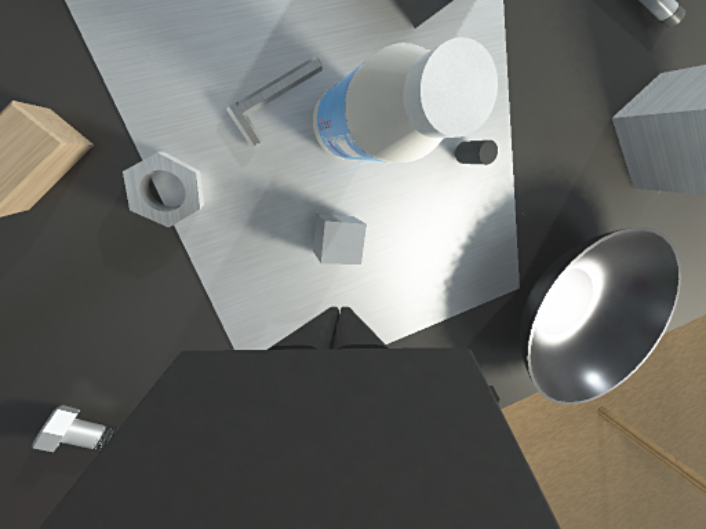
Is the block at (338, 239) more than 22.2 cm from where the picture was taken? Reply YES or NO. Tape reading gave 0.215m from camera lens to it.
NO.
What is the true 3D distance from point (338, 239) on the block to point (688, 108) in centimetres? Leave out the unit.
27.3
